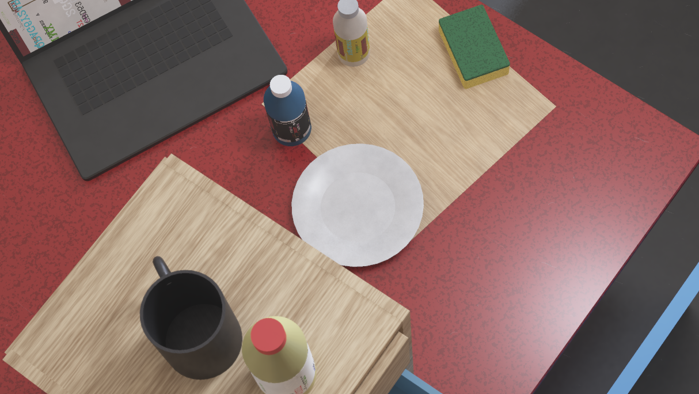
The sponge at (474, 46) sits 1.8 meters from the camera.
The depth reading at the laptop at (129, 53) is 1.9 meters.
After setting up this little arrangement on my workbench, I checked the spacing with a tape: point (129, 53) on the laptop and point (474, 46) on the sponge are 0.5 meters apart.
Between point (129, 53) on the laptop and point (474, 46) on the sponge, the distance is 0.5 meters.
